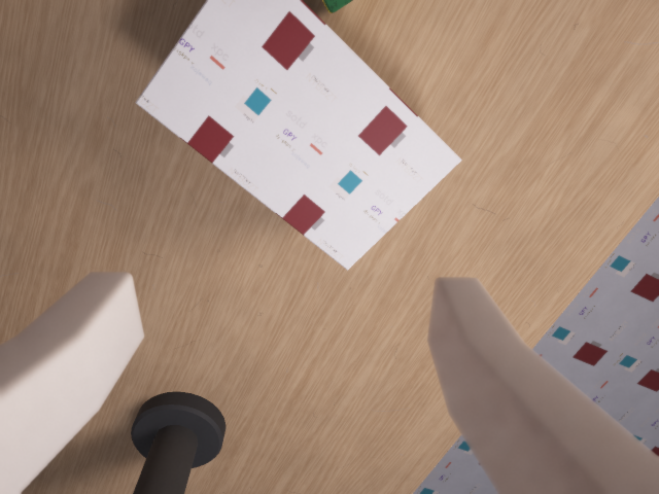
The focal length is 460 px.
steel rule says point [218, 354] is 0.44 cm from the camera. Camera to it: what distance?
I think there's been a mix-up: it looks like 0.436m, not 0.44 cm.

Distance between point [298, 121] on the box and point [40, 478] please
0.508m.

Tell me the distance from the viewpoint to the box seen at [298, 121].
0.247m.

